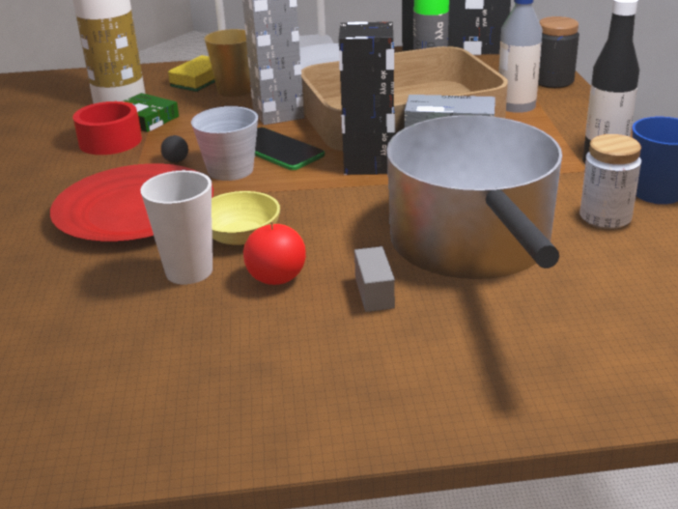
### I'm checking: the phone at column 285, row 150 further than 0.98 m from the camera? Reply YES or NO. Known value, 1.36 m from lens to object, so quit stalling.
YES

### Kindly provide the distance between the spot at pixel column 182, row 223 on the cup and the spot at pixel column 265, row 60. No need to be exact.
0.5 m

